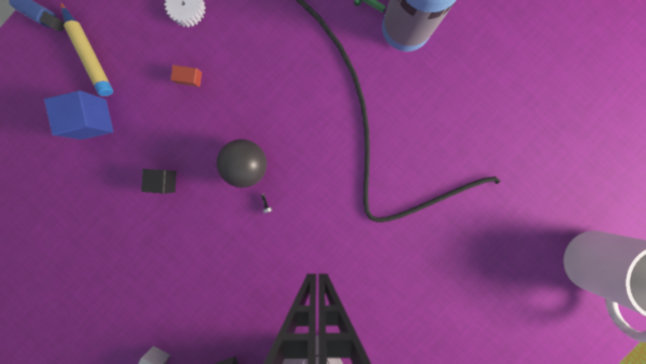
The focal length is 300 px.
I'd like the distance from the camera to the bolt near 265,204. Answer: Around 14.4 inches.
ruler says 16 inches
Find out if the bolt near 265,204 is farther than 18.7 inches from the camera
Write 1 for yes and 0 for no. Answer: 0
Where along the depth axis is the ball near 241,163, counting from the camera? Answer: Around 13.9 inches.
